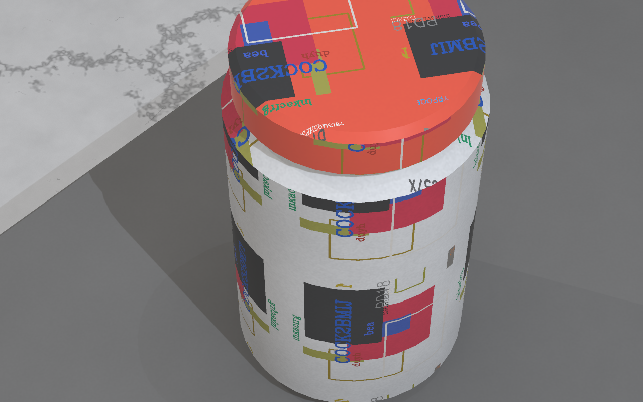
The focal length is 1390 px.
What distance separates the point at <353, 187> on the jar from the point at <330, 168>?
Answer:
0.8 cm
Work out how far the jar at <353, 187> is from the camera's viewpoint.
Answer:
32.8 cm
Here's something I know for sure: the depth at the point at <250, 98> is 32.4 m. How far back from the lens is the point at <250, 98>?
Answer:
32.4 m can't be right. It looks like about 32.4 cm.
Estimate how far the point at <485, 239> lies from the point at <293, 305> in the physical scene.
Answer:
9.9 cm
